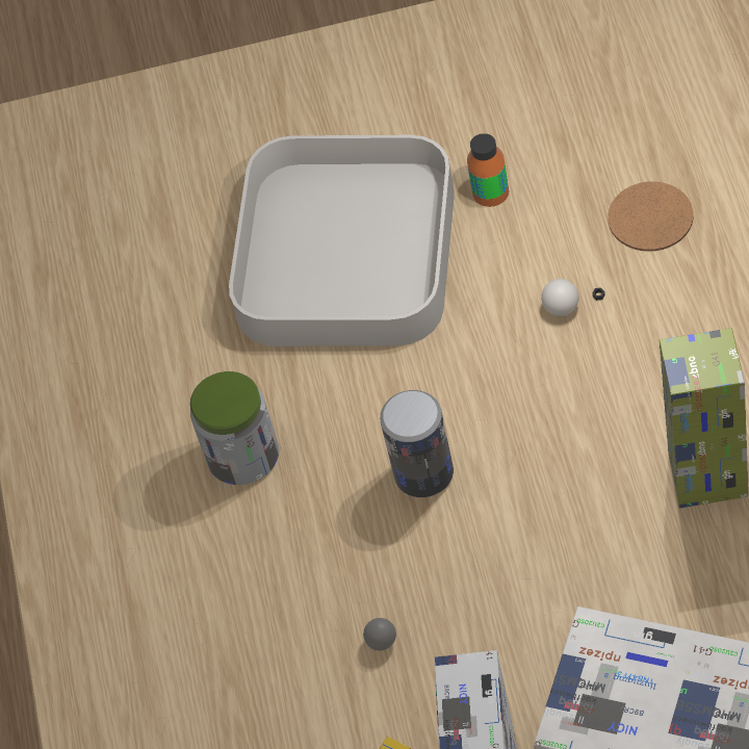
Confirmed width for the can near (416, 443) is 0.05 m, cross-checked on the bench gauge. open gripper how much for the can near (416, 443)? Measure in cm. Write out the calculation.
True size = 5.0 cm (your figure)
So the width is 5.0 cm.
